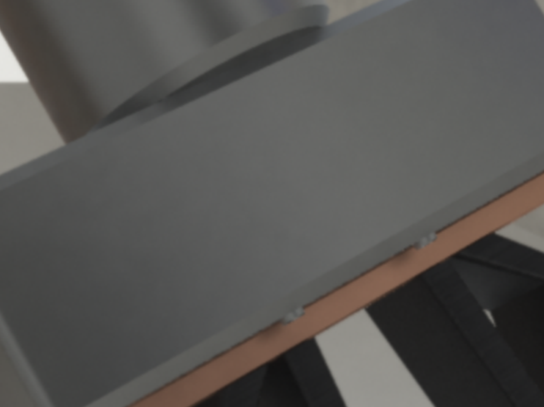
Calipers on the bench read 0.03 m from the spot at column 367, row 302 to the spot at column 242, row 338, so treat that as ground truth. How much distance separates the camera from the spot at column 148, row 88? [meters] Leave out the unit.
0.27
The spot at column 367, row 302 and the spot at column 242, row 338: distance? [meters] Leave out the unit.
0.03
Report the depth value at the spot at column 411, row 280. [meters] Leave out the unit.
0.29
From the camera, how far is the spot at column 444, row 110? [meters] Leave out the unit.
0.29
